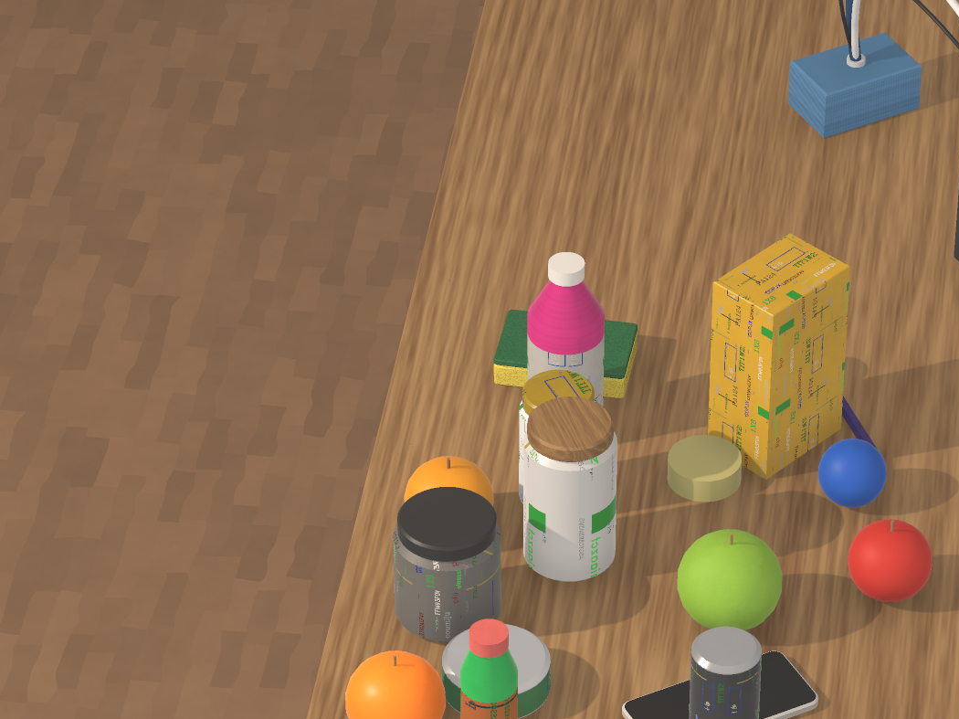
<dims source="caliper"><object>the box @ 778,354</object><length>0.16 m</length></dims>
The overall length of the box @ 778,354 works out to 0.16 m.
